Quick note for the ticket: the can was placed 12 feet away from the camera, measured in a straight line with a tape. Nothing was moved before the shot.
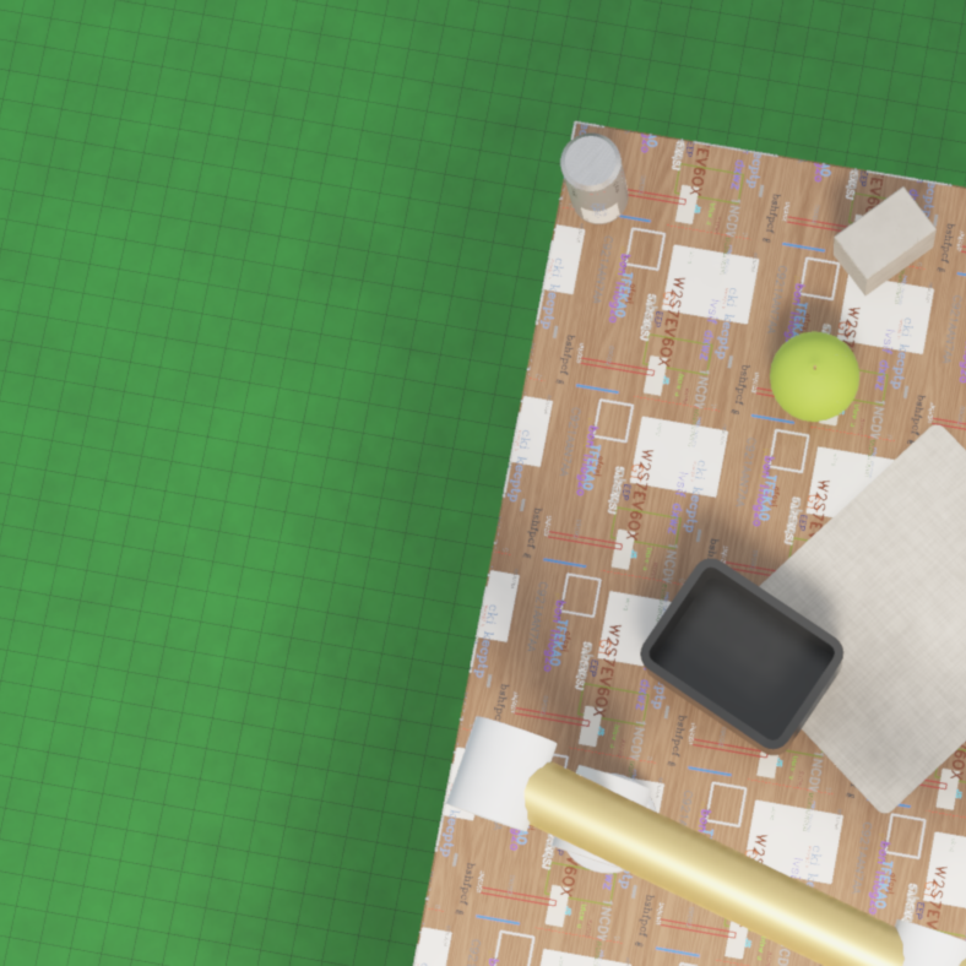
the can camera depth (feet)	12
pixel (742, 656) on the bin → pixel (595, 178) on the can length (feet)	1.9
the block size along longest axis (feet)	0.4
